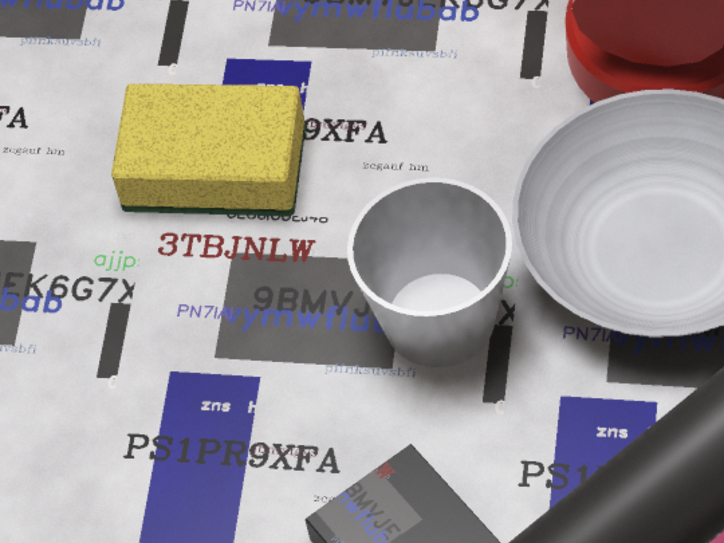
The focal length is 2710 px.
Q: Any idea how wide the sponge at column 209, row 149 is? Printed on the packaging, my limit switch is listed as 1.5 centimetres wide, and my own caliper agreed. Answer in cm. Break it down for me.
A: Depth ≈ 159.2 cm
Endpoints: (207, 214), (209, 85)
Size in the image = √((209 - 207)² + (214 - 85)²) = 129 px
Real size = depth × size in the image / focal length = 159.2 × 129 / 2710 = 7.6 cm
